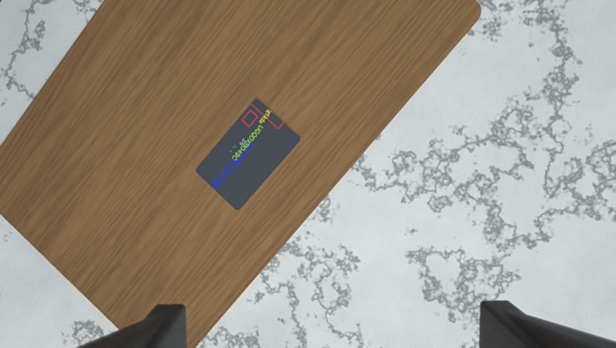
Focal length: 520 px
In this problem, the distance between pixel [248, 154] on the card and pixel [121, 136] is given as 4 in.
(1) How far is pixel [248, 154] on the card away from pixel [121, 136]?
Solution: I get 4 in.
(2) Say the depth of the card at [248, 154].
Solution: 14.9 in.
